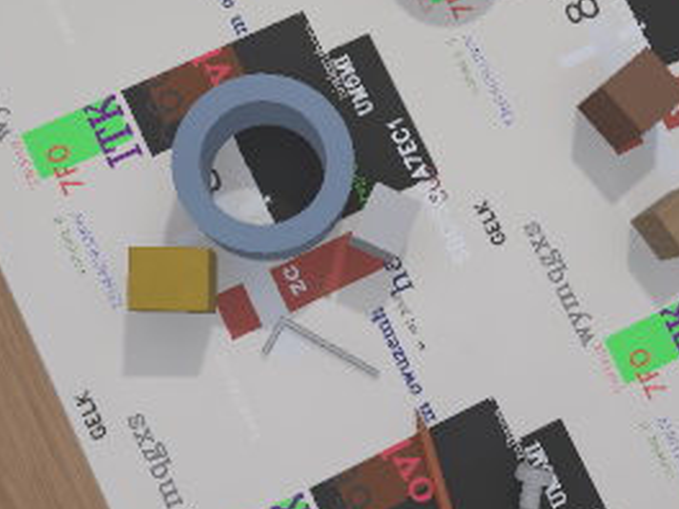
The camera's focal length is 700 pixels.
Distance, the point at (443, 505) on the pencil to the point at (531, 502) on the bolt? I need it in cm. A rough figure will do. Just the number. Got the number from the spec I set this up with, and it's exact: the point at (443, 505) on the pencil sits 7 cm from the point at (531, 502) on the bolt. 7
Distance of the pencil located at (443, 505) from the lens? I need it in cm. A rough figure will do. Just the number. 56
